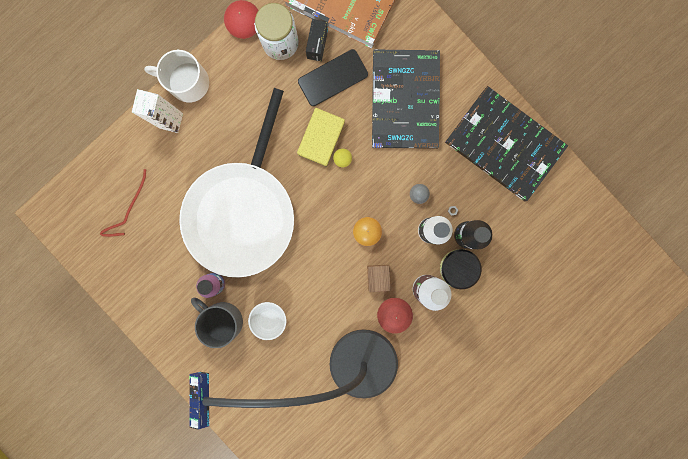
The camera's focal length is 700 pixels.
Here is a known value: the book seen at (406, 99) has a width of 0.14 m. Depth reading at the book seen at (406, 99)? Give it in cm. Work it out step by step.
Actual span: about 14.0 cm (your figure)
Opposite edges: (373, 98), (439, 99)
Apparent span = sqrt((439 - 373)^2 + (99 - 98)^2) = 66 px
Distance from the camera = focal length * actual span / apparent span = 700 * 14.0 / 66 = 148.5 cm
